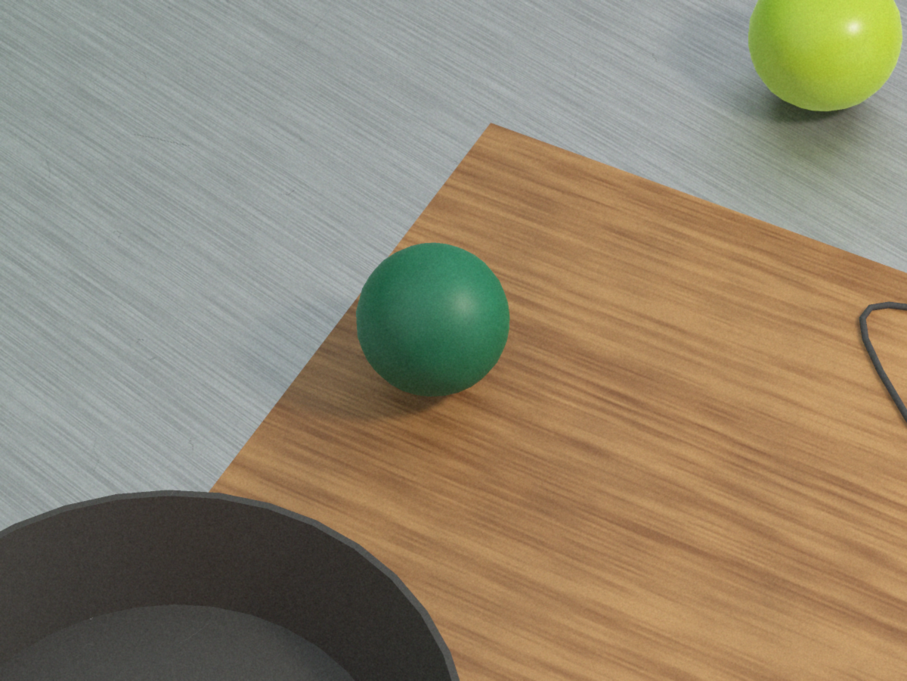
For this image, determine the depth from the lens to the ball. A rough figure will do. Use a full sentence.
Along the camera's viewing axis, the ball is 96 centimetres out.
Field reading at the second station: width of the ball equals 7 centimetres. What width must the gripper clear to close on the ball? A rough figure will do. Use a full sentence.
In reality, the ball is 7 centimetres wide.
